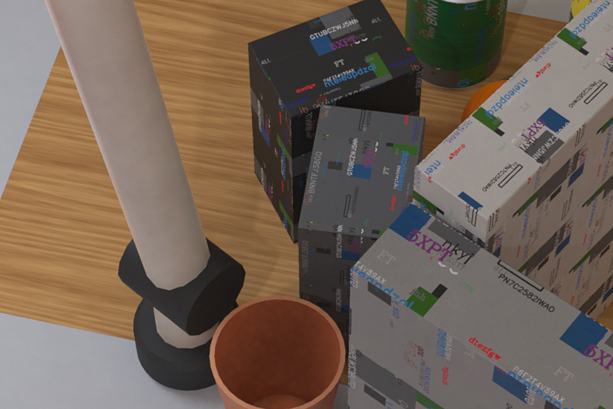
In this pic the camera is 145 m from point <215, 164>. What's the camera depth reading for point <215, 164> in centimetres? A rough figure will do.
About 145cm, going by the photo. Is 145 m a typo?
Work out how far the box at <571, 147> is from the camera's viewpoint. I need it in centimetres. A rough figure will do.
It's about 110cm away.
